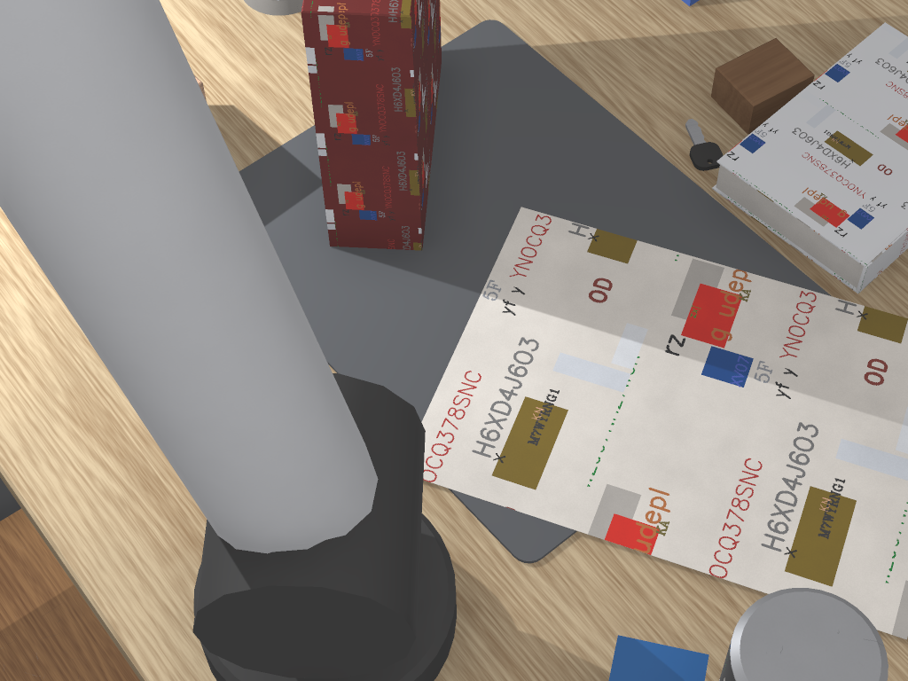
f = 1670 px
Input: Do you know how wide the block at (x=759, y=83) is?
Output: 0.058 metres
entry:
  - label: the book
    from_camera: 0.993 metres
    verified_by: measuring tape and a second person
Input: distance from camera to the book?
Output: 0.993 metres
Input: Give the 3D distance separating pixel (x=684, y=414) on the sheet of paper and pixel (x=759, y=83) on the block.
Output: 0.233 metres
